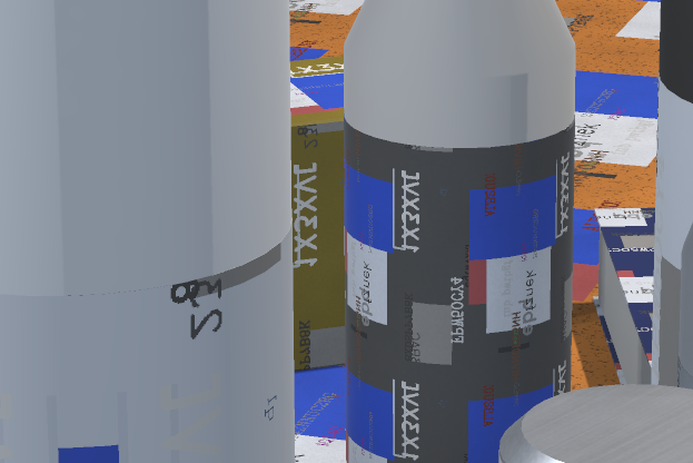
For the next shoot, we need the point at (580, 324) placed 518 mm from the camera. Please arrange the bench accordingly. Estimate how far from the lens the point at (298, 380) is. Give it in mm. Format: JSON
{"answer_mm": 1009}
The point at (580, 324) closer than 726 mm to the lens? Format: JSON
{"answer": false}
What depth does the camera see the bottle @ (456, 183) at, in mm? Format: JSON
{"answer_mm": 855}
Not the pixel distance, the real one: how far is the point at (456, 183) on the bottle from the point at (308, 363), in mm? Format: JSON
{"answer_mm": 174}
